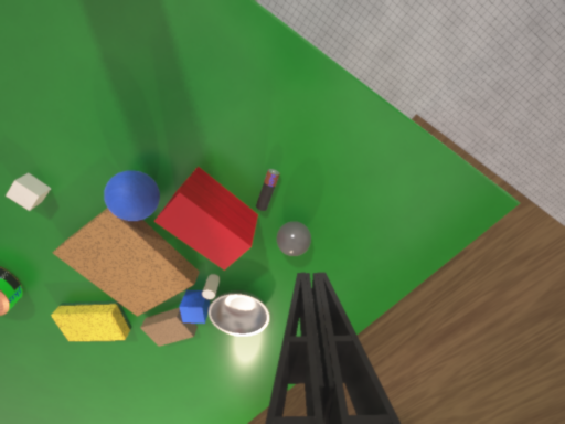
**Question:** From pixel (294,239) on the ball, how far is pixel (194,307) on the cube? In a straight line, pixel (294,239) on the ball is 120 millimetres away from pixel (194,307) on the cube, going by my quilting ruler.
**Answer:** The Euclidean distance from pixel (294,239) on the ball to pixel (194,307) on the cube measures 120 millimetres.

